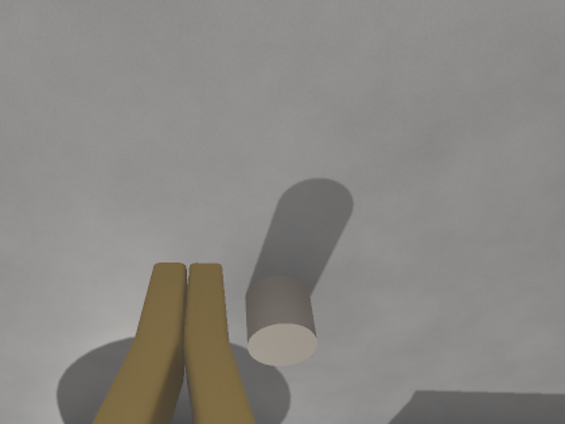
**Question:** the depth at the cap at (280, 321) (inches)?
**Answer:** 9.7 inches.

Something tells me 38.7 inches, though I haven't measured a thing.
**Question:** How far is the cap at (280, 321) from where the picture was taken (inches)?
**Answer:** 9.7 inches.

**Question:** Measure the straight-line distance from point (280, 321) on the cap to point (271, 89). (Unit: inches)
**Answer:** 3.9 inches.

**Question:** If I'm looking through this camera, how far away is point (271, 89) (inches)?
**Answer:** 8.1 inches.

